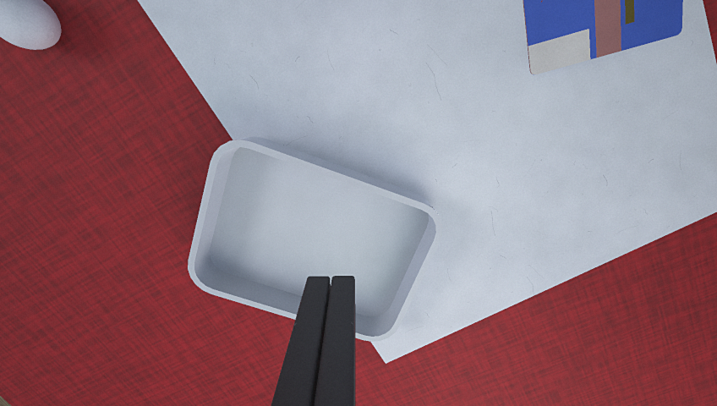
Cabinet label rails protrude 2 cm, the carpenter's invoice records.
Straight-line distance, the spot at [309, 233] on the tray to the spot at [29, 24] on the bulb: 18 cm.
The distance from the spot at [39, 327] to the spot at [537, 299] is 38 cm.
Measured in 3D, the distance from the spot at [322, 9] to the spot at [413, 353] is 25 cm.
